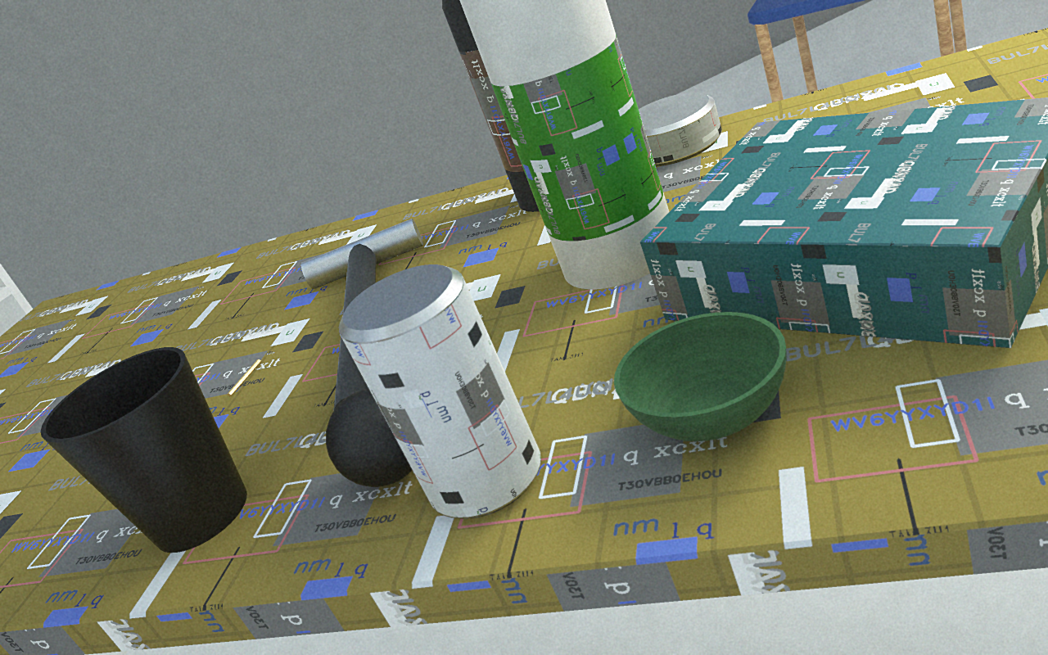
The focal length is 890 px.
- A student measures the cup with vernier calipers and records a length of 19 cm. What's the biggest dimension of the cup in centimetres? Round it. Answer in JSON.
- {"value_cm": 19}
